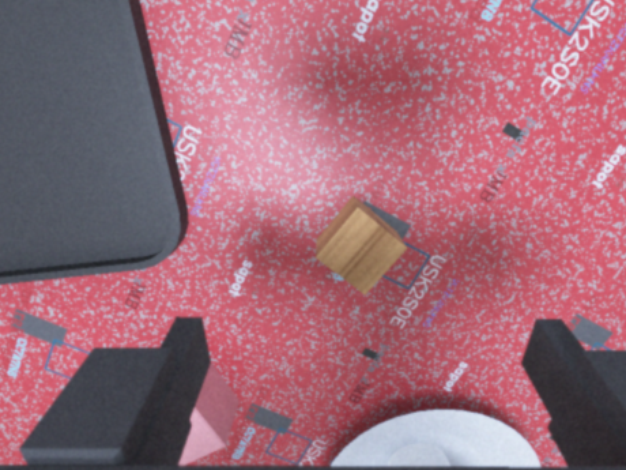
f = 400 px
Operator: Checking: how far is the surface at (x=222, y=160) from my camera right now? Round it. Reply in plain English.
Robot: The distance from the camera to the surface at (x=222, y=160) is 24 cm.
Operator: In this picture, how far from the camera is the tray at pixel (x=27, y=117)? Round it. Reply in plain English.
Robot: The tray at pixel (x=27, y=117) sits 23 cm from the camera.
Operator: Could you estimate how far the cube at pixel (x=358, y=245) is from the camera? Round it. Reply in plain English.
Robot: The depth of the cube at pixel (x=358, y=245) is 21 cm.
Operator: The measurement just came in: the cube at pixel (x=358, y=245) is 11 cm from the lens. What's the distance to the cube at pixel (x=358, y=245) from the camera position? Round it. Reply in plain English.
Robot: The camera depth at the cube at pixel (x=358, y=245) is 11 cm.
